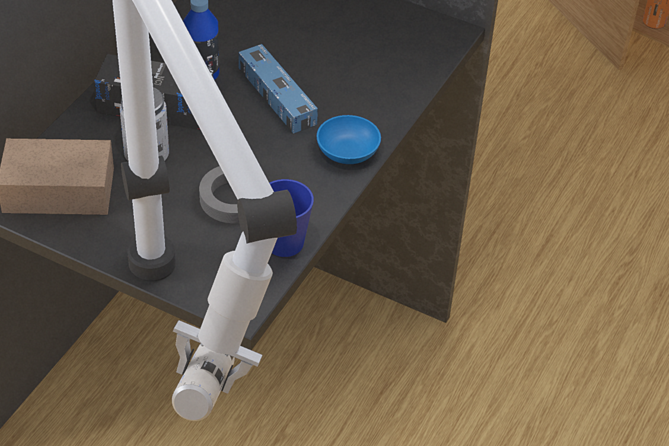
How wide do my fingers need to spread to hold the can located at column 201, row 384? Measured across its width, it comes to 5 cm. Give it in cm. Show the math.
Actual size = 5.0 cm (as stated)
Answer: 5.0 cm
